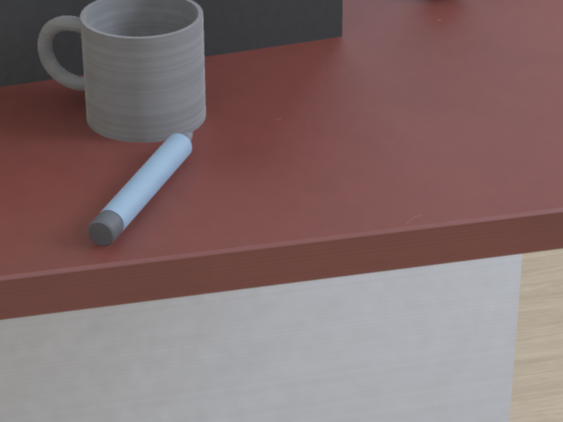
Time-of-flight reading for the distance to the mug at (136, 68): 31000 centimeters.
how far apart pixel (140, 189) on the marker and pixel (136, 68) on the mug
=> About 10.3 centimeters apart.
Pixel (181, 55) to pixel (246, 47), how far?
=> Somewhere around 15.7 centimeters.
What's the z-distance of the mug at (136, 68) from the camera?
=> That 31000 centimeters doesn't fit this picture. I'd estimate 108.8 centimeters.
